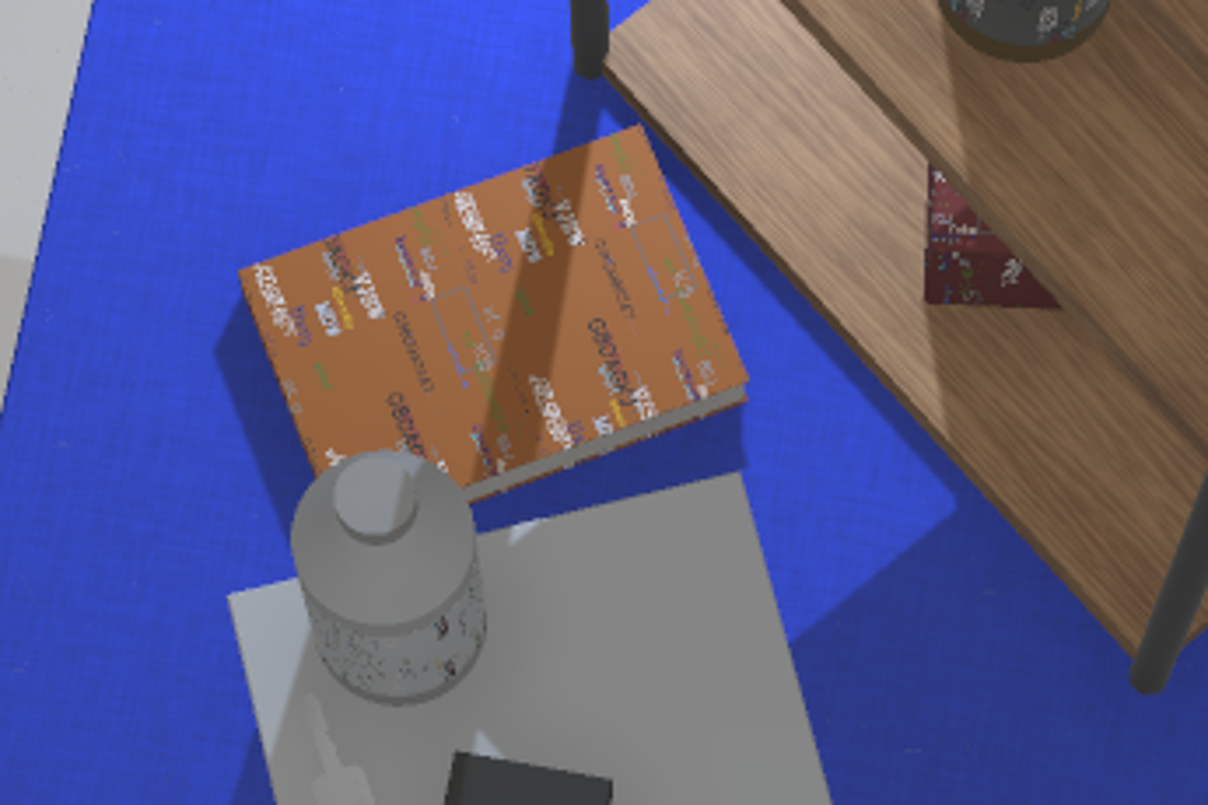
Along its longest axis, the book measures 0.18m.
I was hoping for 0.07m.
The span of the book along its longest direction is 0.18m.
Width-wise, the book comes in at 0.13m.
